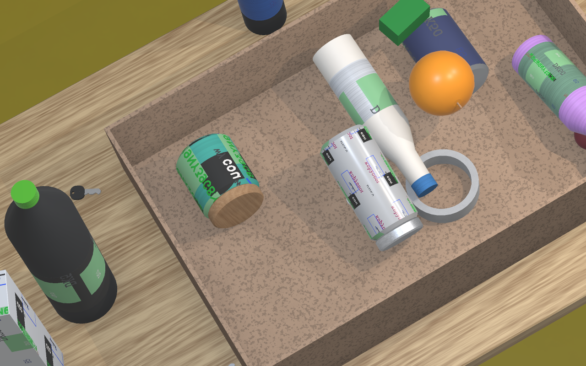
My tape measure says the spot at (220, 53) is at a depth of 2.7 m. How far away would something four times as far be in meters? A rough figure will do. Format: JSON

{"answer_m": 10.8}

